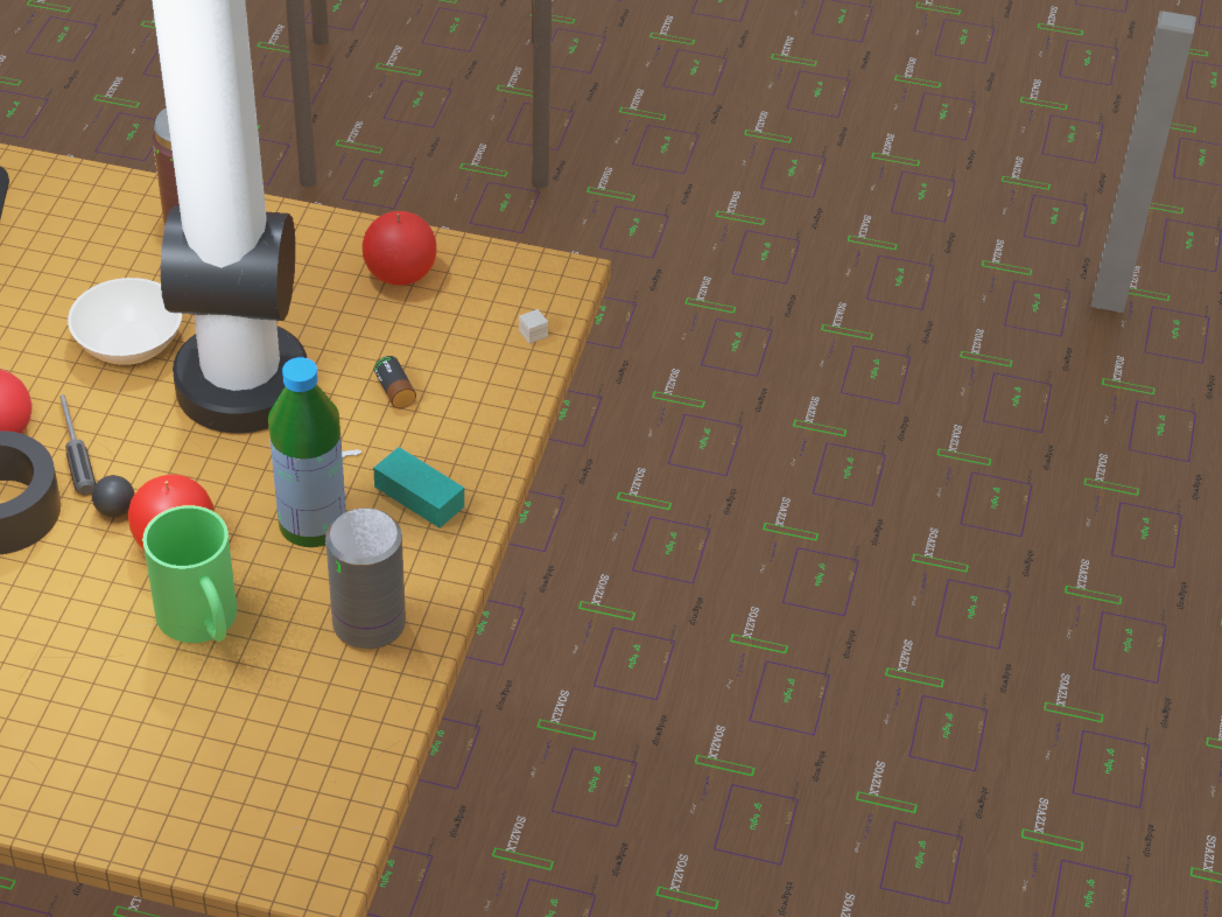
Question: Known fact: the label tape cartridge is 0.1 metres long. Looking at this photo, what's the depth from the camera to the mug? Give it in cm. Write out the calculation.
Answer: Actual size: about 12.2 cm
Edge pixels: (181, 506), (198, 641)
Apparent size = sqrt((198 - 181)^2 + (641 - 506)^2) = 136 px
Focal length: about 2490 px
Depth = focal length * actual size / apparent size = 2490 * 12.2 / 136 = 223.4 cm
